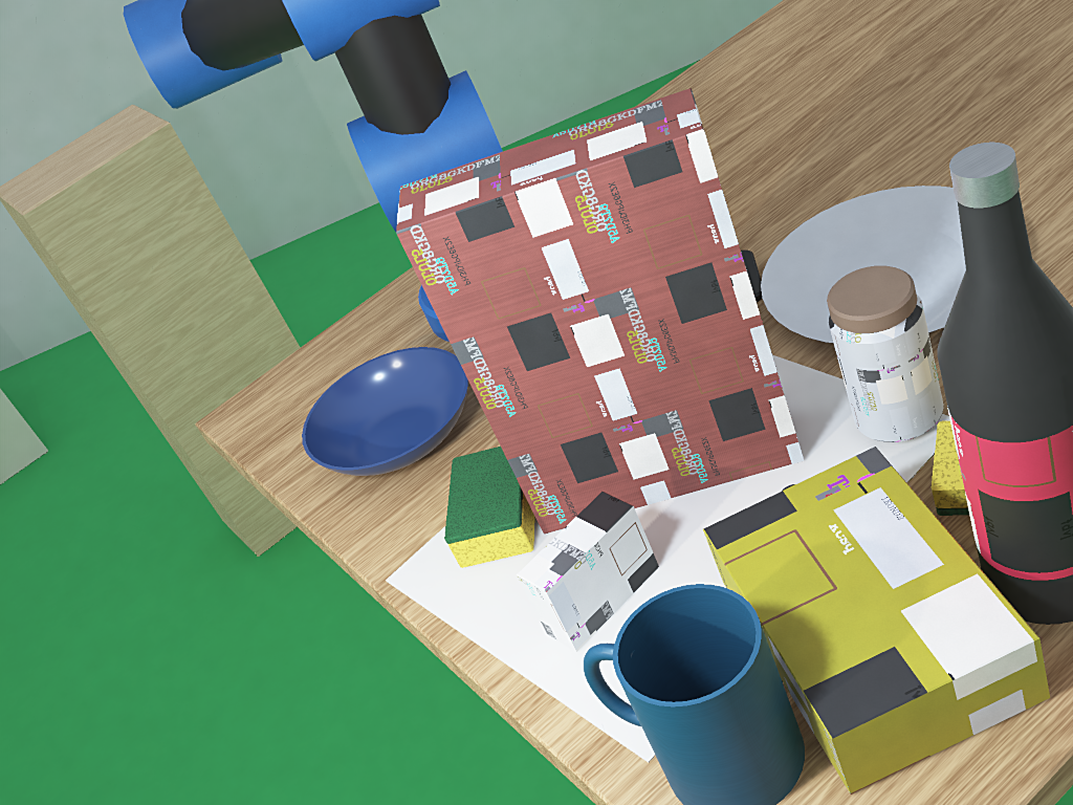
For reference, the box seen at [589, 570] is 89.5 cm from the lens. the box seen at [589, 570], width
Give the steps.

Depth ≈ 89.5 cm (as stated)
Endpoints: (539, 620), (638, 521)
Apparent size = √((638 - 539)² + (620 - 521)²) = 140 px
Focal length ≈ 1340 px
Real size = depth × apparent size / focal length = 89.5 × 140 / 1340 = 9.4 cm
